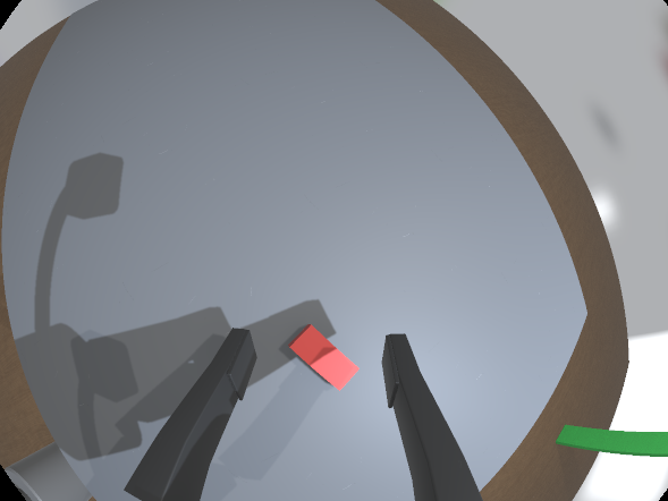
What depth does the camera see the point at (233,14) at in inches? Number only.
9.5
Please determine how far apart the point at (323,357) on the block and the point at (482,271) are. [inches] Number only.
7.1
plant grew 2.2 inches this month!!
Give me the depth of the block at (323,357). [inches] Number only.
6.1
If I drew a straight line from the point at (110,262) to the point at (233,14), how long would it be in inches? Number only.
15
